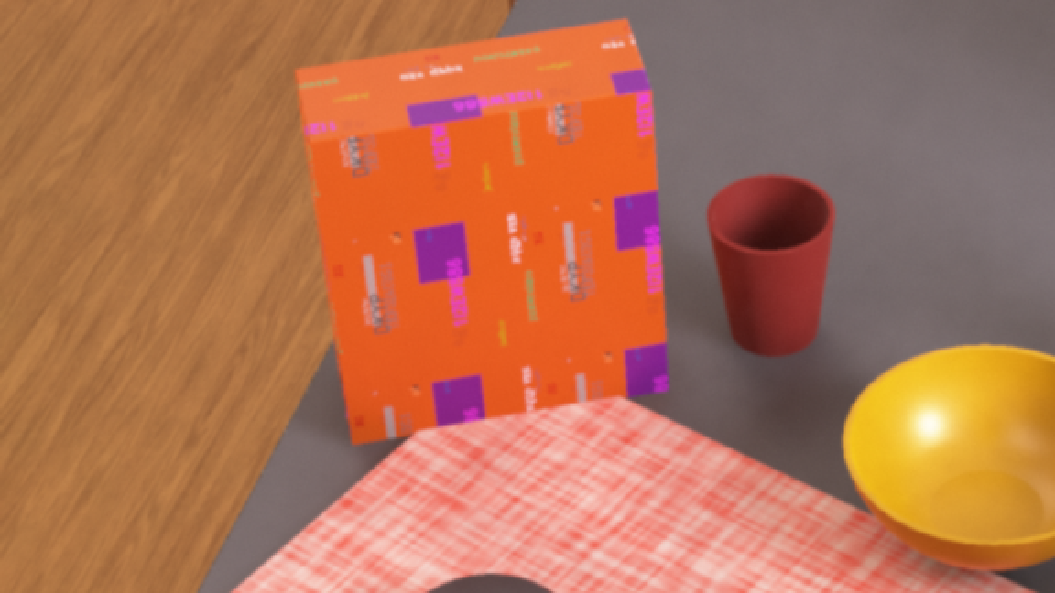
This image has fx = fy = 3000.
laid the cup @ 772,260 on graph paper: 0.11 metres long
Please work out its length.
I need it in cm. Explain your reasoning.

Physical size ≈ 11.0 cm (given)
Answer: 11.0 cm
